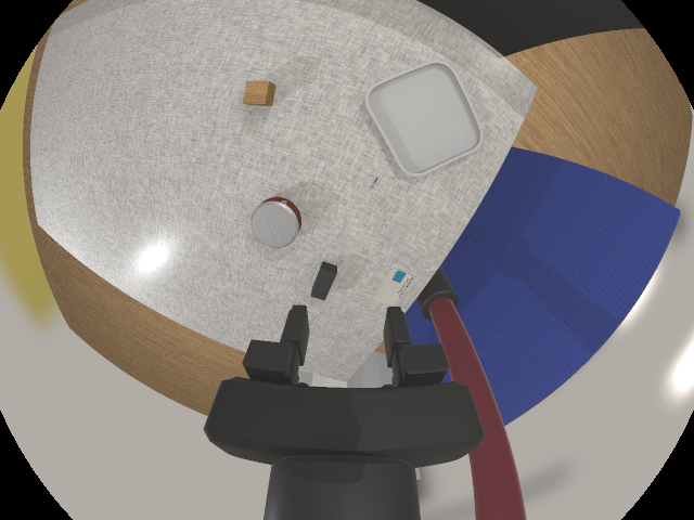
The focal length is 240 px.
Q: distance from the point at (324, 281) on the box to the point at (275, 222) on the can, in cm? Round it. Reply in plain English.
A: As the crow flies, the point at (324, 281) on the box to the point at (275, 222) on the can is 14 cm.
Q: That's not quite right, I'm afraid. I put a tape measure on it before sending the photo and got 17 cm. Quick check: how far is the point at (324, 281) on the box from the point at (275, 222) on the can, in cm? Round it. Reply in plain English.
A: The direct distance between the point at (324, 281) on the box and the point at (275, 222) on the can works out to 17 cm.
